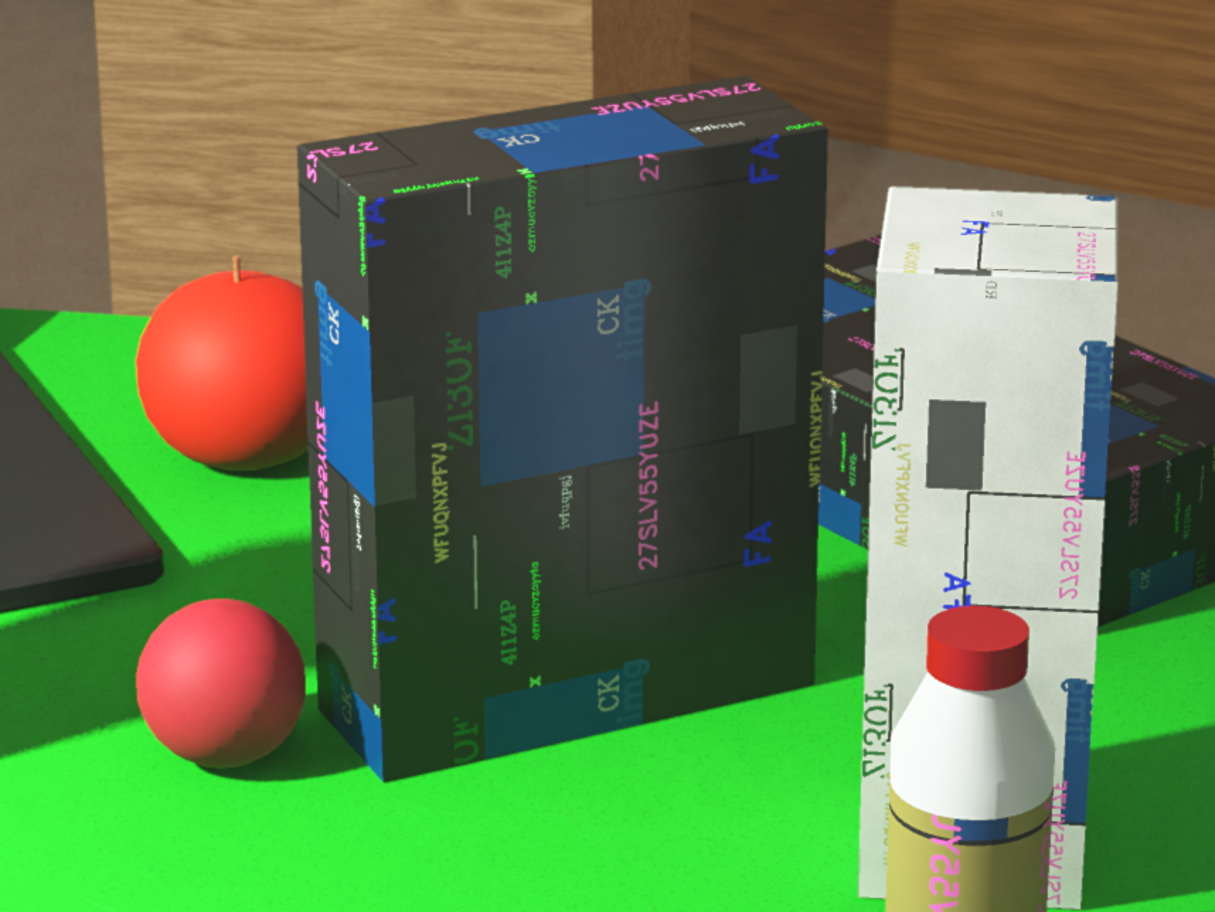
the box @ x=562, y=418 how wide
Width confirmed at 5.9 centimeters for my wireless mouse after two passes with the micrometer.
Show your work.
Depth ~ 135.3 cm
Edge pixels: (307, 438), (820, 419)
Span in pixels = sqrt((820 - 307)**2 + (438 - 419)**2) = 513 px
Focal length ~ 4010 px
True span = depth * span in pixels / focal length = 135.3 * 513 / 4010 = 17.3 cm
